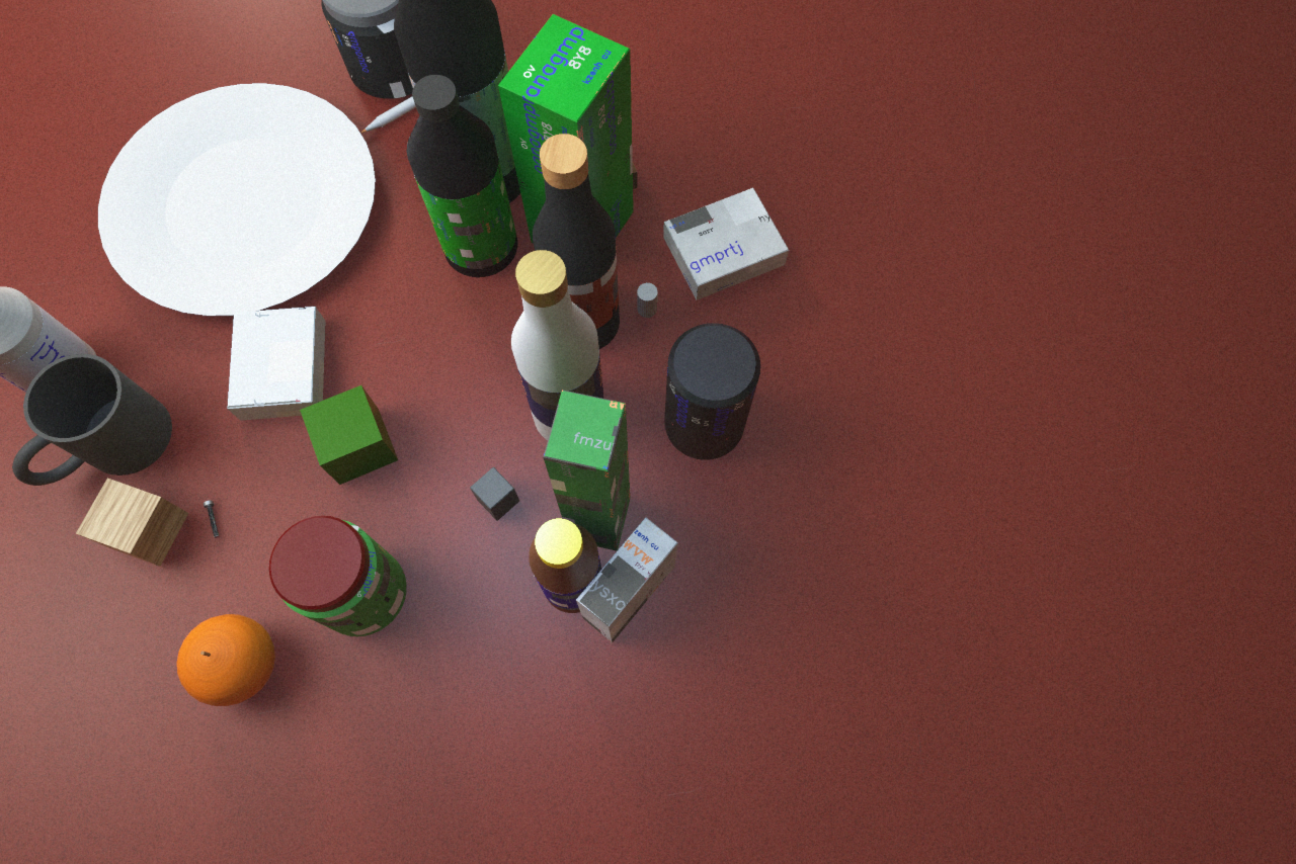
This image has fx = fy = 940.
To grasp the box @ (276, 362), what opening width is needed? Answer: I'd put it at 7.3 centimetres.
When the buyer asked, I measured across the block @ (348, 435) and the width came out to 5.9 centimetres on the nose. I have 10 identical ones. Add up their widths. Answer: It works out to 59 centimetres.
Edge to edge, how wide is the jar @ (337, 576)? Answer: 7.3 centimetres wide.
